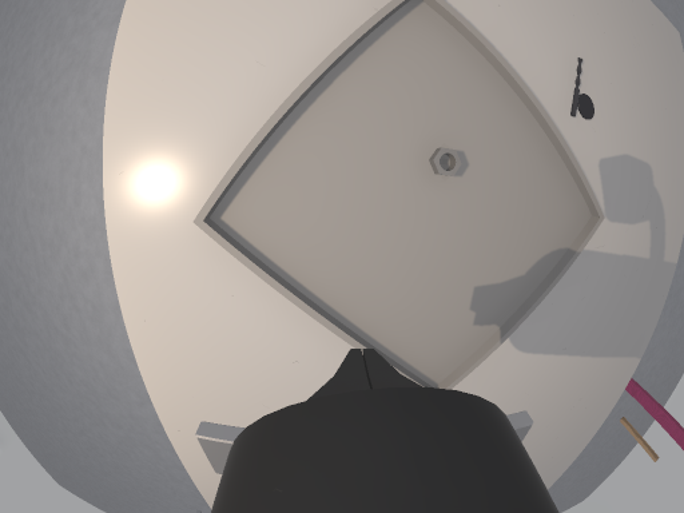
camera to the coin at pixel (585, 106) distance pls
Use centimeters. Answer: 14.9 centimeters
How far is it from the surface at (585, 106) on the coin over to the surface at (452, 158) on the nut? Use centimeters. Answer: 14.3 centimeters
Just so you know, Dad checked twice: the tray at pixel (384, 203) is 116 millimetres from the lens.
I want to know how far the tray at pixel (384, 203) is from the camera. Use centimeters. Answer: 11.6 centimeters
